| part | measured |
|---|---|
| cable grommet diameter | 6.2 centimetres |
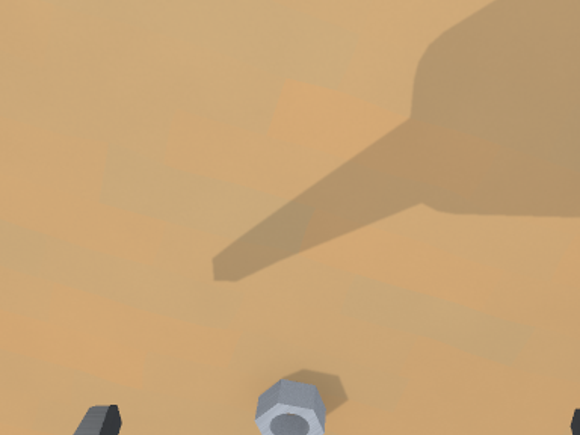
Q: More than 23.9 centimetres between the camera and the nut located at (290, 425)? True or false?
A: false
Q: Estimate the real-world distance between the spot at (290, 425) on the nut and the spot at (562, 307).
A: 7.8 centimetres or so.
